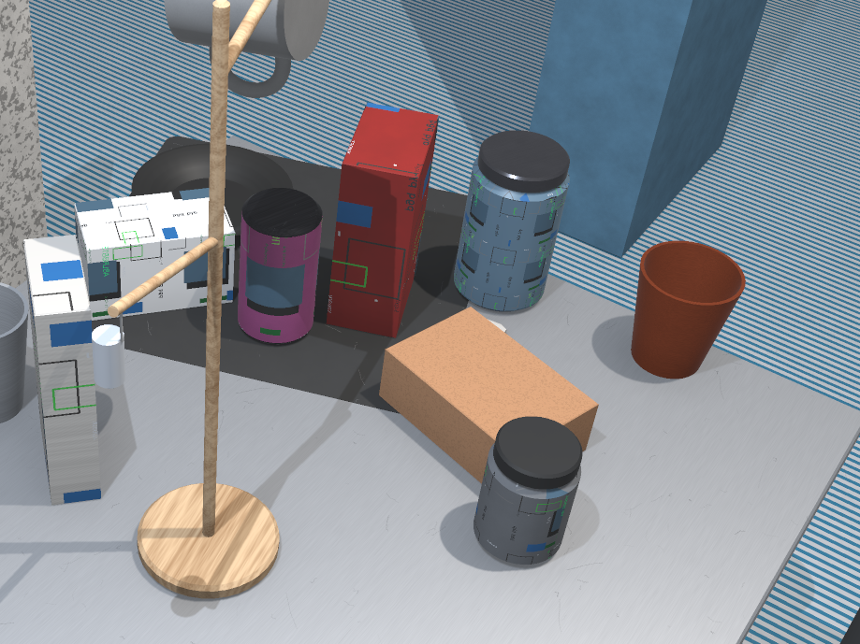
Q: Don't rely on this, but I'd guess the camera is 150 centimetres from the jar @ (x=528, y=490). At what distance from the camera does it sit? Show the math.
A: Physical size ≈ 10.9 cm
Opposite edges: (510, 562), (546, 418)
Apparent size = sqrt((546 - 510)^2 + (562 - 418)^2) = 148 px
Focal length ≈ 1370 px
Depth = focal length * physical size / apparent size = 1370 * 10.9 / 148 = 100.9 cm
